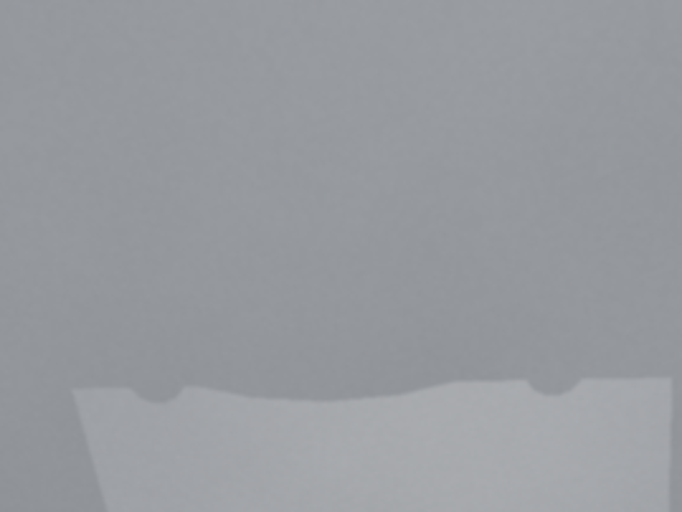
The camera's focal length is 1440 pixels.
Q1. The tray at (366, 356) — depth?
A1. 131 mm

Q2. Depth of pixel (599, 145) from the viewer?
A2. 121 mm

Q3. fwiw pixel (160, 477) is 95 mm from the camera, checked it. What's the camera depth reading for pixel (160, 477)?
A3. 95 mm

